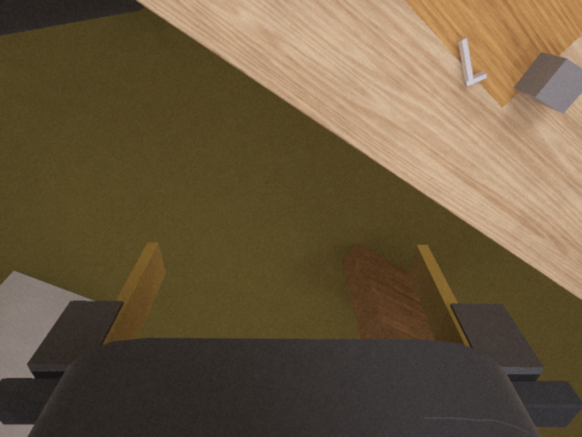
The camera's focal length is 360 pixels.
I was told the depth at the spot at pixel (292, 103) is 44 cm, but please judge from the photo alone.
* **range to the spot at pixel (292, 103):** 39 cm
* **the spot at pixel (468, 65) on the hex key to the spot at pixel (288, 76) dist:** 18 cm
